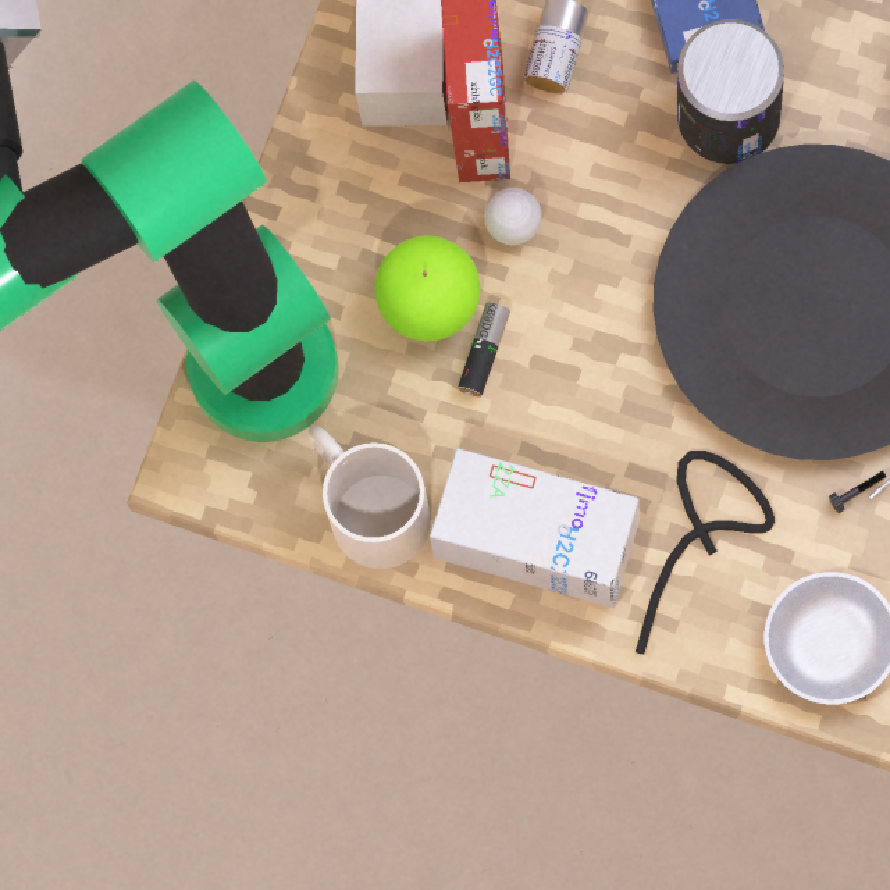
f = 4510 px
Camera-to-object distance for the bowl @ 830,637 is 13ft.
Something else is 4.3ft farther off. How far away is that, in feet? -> 17.3ft
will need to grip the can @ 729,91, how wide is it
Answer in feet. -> 0.3ft
